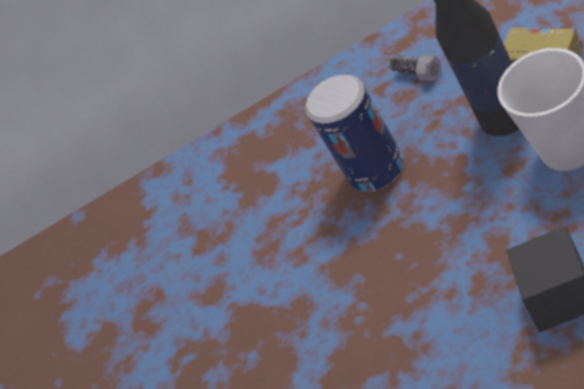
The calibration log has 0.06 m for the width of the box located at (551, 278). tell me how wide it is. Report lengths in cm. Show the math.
True size = 6.0 cm (your figure)
No estimate is needed, so the answer is 6.0 cm.
